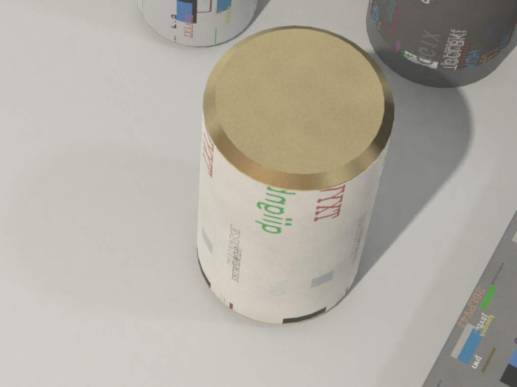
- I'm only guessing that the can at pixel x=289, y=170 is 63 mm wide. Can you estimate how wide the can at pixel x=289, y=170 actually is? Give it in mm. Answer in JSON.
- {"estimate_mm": 64}
